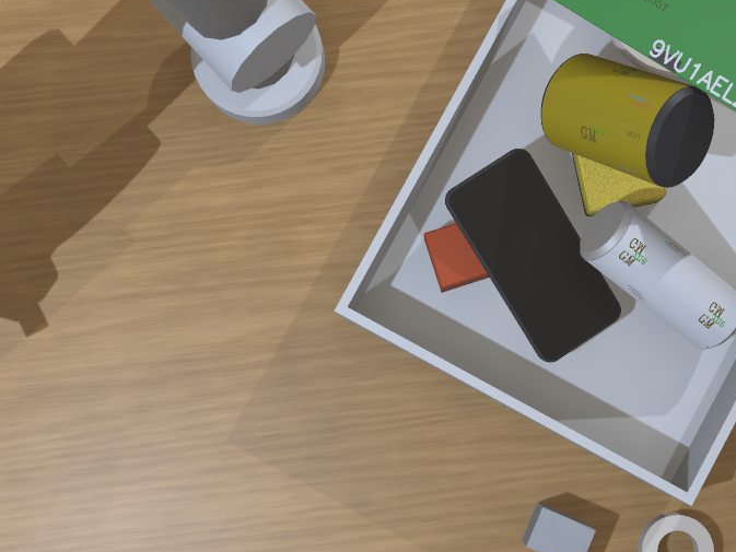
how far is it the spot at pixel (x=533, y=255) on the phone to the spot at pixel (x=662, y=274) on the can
100 mm

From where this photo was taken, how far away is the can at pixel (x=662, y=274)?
922 mm

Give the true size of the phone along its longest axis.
155 mm

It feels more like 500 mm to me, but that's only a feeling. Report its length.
155 mm

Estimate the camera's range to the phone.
955 mm

